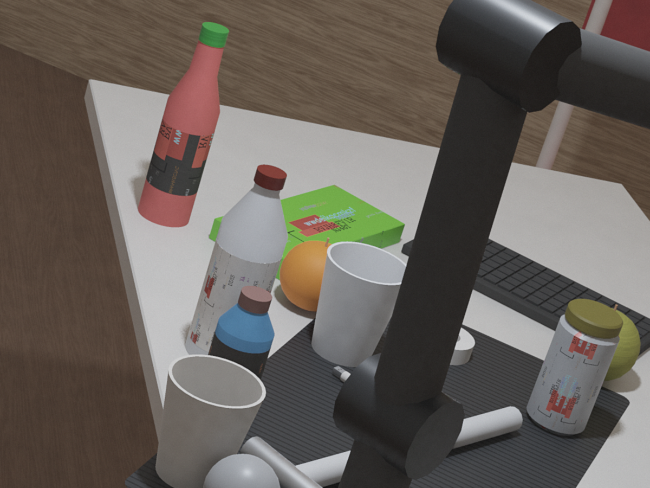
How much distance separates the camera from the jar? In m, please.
1.97 meters

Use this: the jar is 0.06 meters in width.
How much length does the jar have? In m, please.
0.14 meters

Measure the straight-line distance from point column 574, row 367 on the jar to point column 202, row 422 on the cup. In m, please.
0.45 meters

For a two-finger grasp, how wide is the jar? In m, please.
0.06 meters

